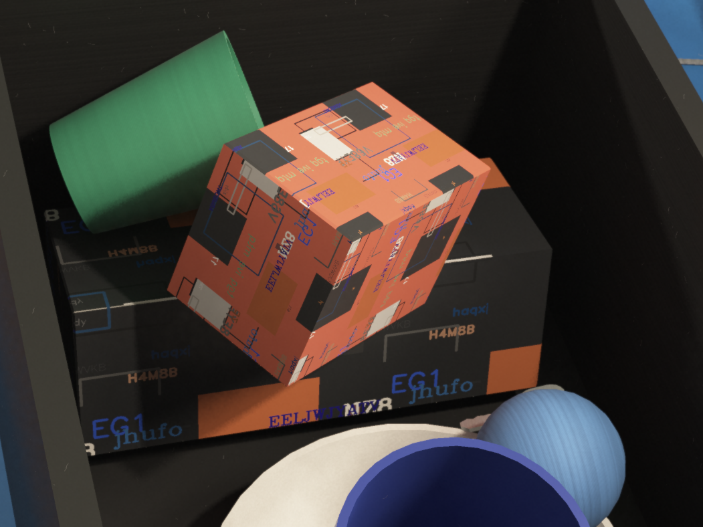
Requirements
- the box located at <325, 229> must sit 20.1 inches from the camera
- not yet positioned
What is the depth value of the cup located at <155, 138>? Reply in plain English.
Depth: 27.6 inches.

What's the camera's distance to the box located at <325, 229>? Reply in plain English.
Roughly 24.8 inches.

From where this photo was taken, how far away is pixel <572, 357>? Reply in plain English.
Approximately 32 inches.

